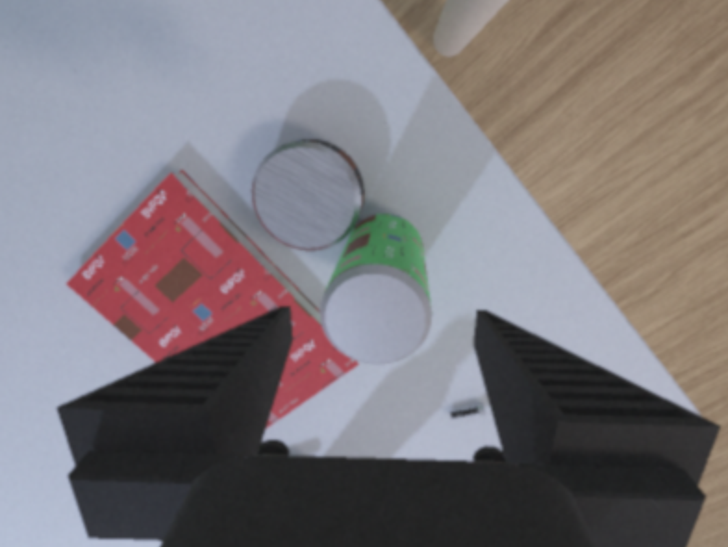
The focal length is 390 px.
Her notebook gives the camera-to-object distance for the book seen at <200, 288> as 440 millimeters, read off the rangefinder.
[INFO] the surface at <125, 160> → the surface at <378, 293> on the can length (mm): 328
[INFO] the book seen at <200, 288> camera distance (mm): 440
